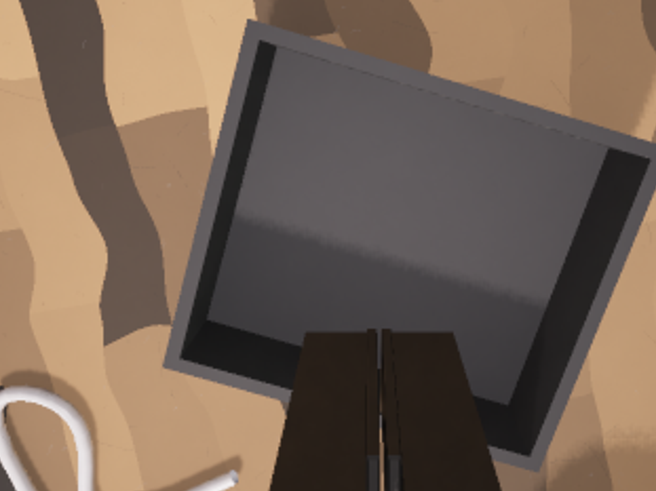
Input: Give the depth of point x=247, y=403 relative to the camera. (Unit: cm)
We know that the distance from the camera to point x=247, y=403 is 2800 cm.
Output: It looks closer to 28.3 cm, so I'd double-check that 2800 cm.
